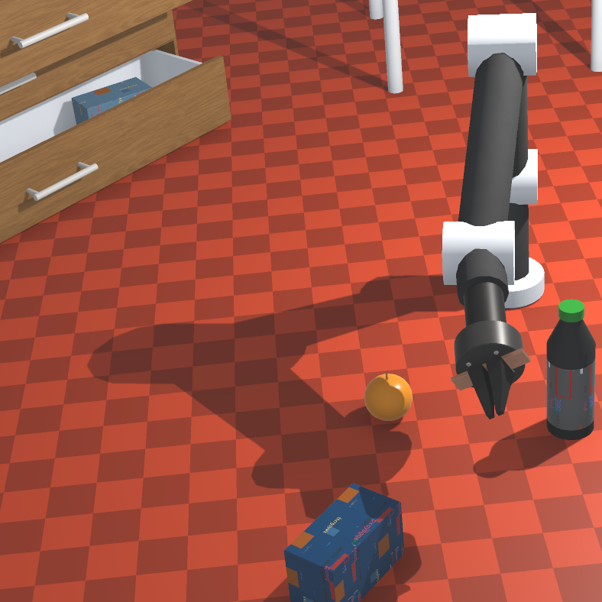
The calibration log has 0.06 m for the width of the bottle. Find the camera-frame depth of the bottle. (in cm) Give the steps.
Physical size = 6.0 cm (from the question)
Edge pixels: (546, 369), (594, 369)
Size in pixels = 594 - 546 = 48 px
Focal length ≈ 1420 px
Distance = focal length * physical size / size in pixels = 1420 * 6.0 / 48 = 177.5 cm
